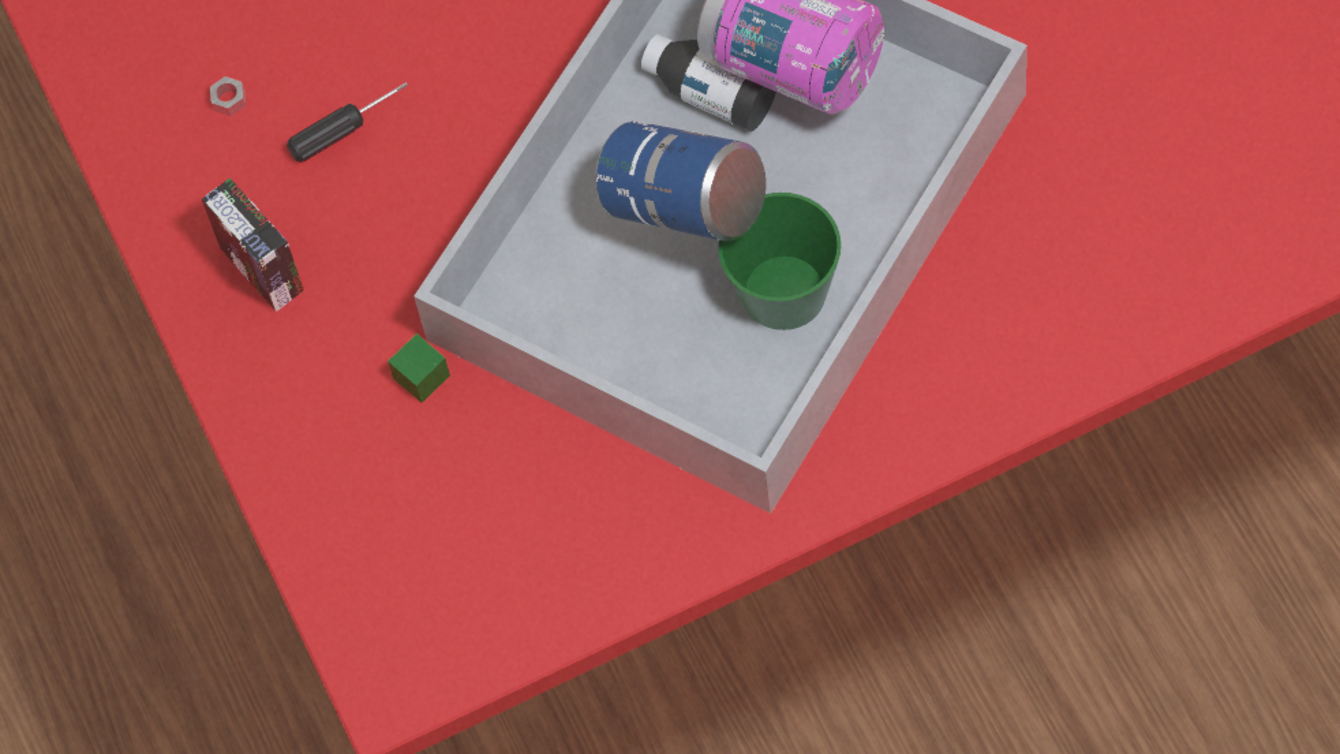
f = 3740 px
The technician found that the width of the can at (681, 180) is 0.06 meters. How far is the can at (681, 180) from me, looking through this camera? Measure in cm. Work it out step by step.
True size ~ 6.0 cm (your figure)
Edges: (671, 229), (690, 131)
Apparent size = sqrt((690 - 671)**2 + (229 - 131)**2) = 100 px
Distance = focal length * true size / apparent size = 3740 * 6.0 / 100 = 224.4 cm
